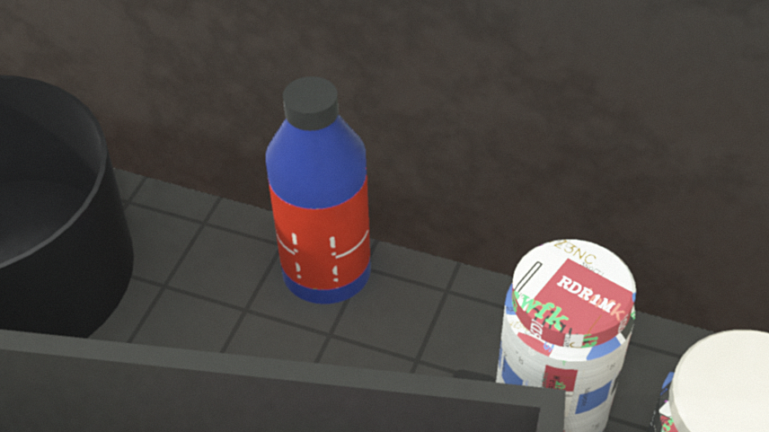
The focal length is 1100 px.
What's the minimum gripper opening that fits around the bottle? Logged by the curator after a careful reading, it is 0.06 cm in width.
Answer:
It looks closer to 0.06 meters, so I'd double-check that 0.06 cm.
